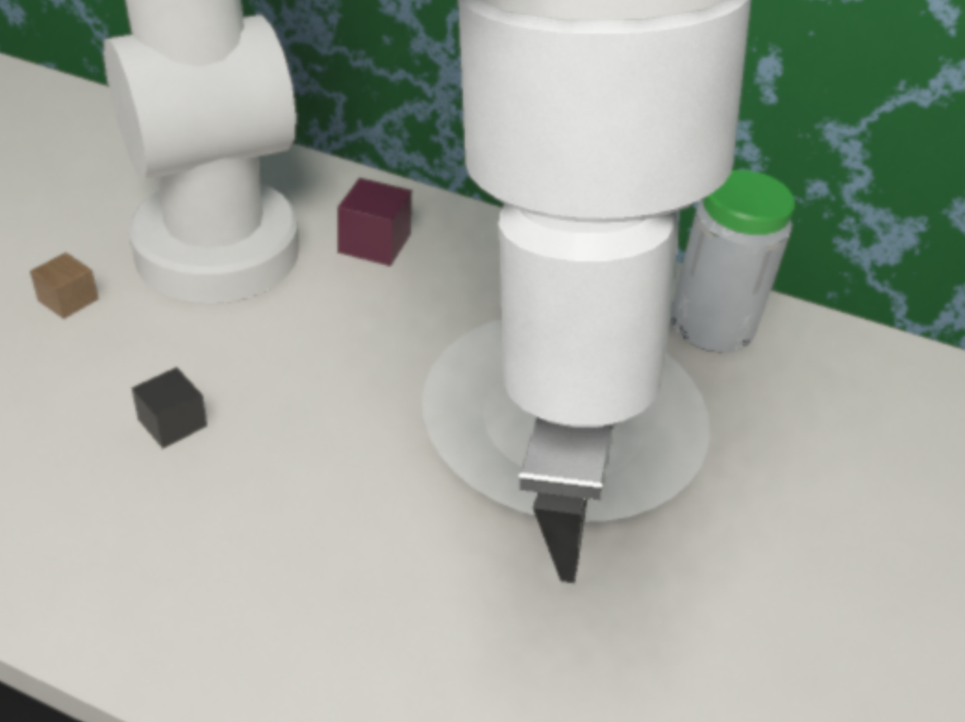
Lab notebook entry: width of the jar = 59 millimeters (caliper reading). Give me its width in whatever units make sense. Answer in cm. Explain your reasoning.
Actual size = 5.9 cm (given)
There's nothing to calculate: the width is 5.9 cm.
